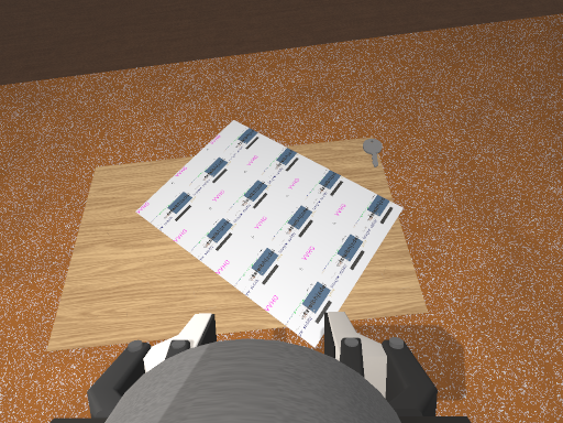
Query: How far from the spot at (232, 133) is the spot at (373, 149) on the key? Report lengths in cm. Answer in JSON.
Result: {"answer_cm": 22}
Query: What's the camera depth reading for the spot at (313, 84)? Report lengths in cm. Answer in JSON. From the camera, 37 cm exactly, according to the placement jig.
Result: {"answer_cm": 37}
